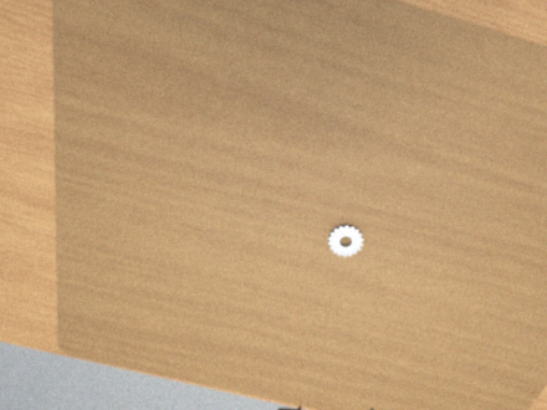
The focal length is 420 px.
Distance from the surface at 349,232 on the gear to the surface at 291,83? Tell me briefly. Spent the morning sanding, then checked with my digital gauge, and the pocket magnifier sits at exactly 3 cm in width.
Around 14 cm.

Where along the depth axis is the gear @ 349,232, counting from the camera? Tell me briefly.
39 cm.

